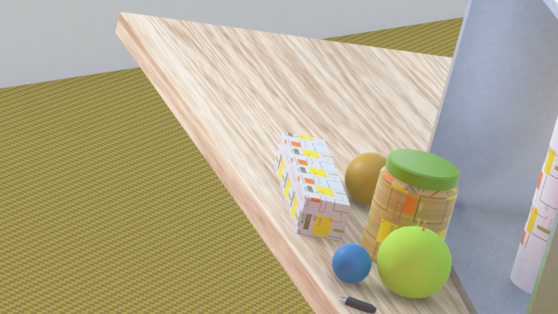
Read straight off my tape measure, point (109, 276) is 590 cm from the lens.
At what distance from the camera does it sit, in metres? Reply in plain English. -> According to the information above, 5.9 metres.
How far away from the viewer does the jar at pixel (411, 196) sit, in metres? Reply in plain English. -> That's 3.21 metres.
